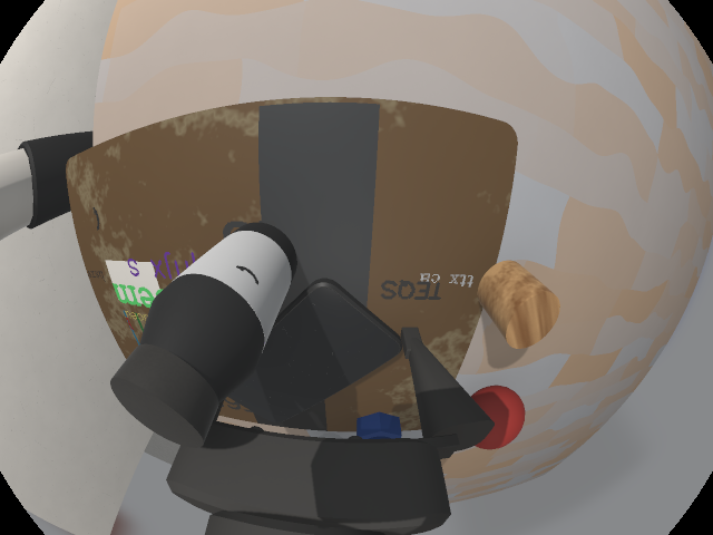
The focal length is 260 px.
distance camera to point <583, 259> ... 137 mm
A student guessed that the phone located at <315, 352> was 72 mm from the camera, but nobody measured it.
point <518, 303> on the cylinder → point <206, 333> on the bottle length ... 128 mm
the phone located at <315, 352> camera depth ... 154 mm
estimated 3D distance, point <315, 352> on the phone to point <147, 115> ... 183 mm
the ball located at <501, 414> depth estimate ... 146 mm
